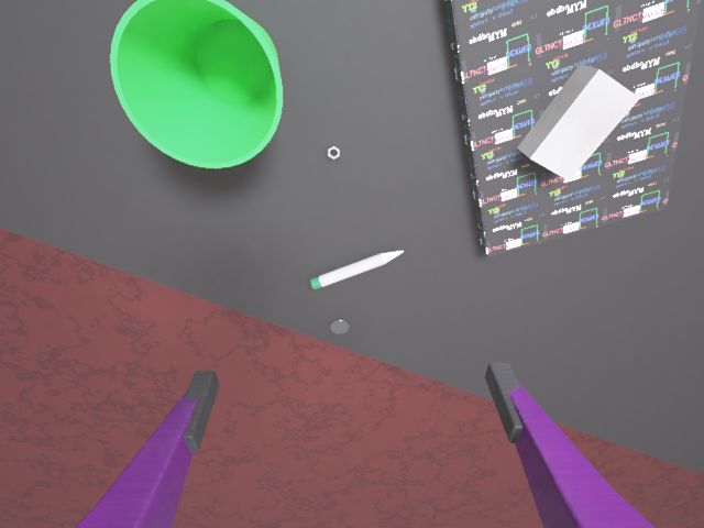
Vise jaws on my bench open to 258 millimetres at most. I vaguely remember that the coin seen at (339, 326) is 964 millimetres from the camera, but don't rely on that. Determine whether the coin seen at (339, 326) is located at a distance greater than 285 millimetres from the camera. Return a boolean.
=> True
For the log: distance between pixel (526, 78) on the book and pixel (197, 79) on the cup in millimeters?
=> That's roughly 243 millimetres.
